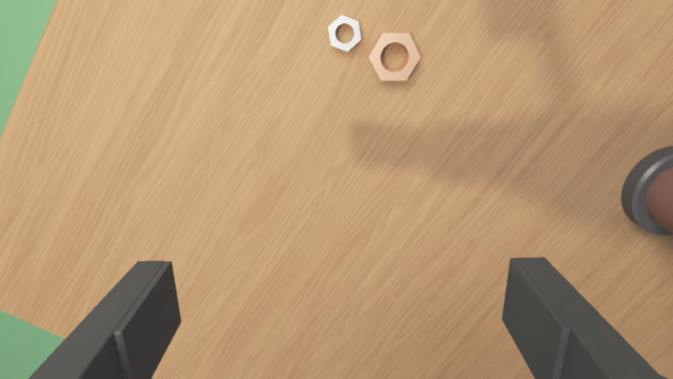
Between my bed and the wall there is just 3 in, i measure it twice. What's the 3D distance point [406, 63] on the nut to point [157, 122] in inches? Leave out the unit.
9

